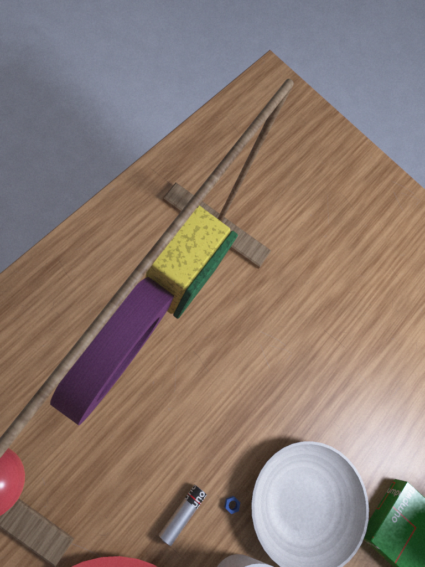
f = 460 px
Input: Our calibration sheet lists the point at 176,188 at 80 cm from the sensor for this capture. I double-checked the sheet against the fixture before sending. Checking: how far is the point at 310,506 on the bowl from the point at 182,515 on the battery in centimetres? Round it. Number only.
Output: 20
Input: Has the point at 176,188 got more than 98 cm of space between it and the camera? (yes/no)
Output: no
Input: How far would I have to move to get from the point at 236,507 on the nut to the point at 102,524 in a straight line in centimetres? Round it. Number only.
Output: 19
